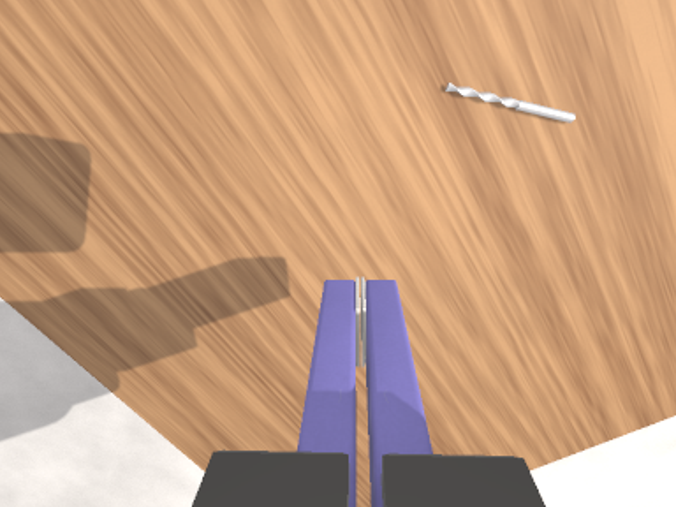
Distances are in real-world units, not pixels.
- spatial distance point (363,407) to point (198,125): 16.1 cm
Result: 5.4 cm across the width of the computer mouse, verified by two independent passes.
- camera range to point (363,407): 19.3 cm
